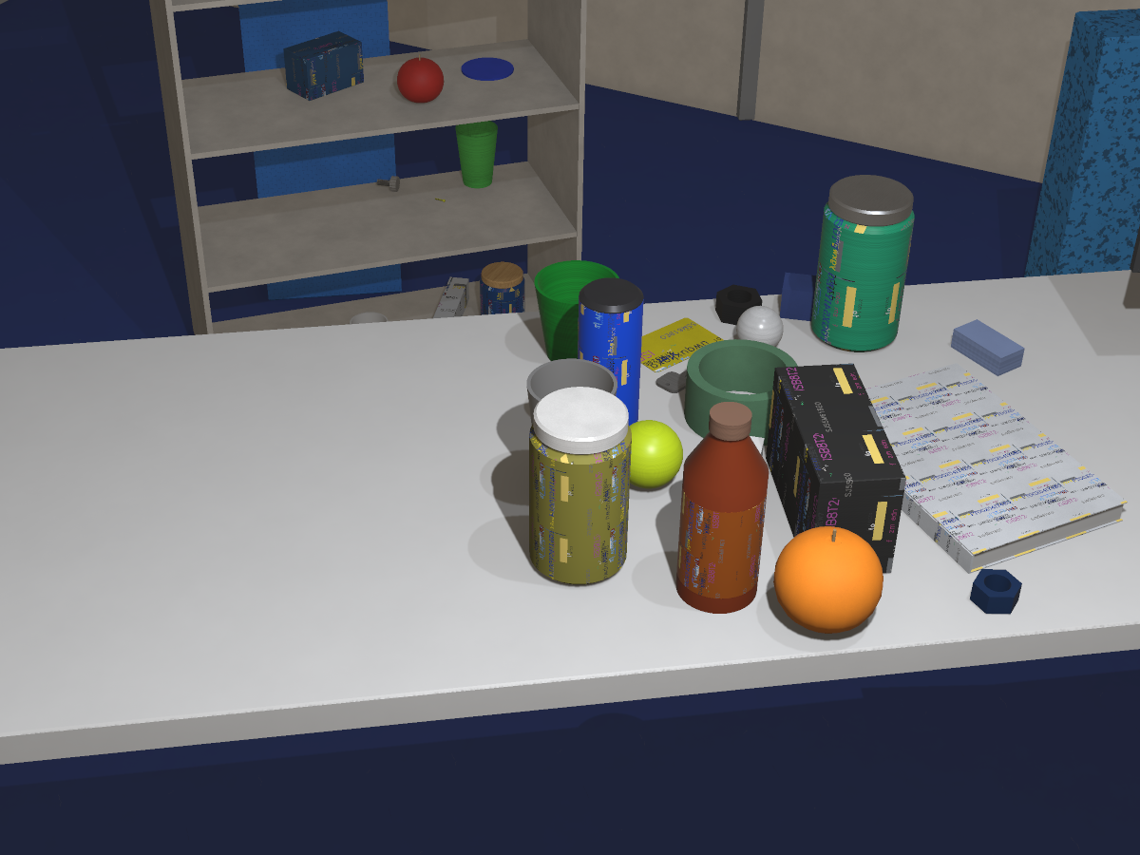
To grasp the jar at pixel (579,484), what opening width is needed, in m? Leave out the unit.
0.07
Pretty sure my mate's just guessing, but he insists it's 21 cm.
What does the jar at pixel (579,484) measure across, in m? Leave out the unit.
0.07
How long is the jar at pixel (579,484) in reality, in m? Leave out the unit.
0.15
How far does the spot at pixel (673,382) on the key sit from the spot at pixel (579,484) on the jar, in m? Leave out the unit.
0.31
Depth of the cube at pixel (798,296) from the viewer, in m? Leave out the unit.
1.61
